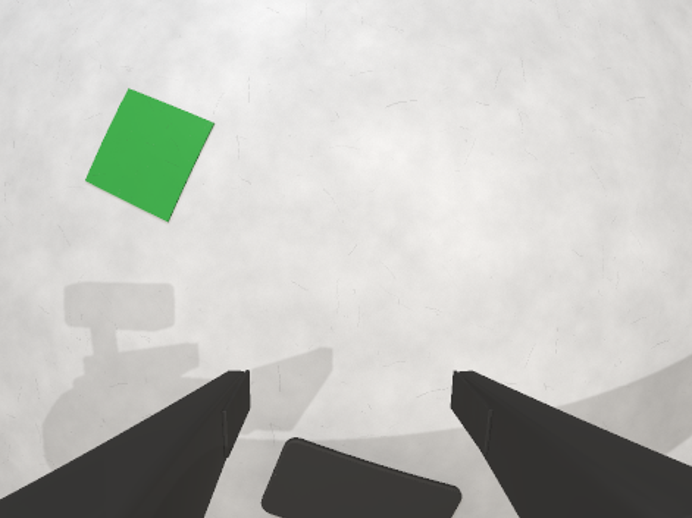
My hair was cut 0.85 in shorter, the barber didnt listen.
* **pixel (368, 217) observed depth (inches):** 13
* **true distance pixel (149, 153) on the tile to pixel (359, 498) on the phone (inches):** 13
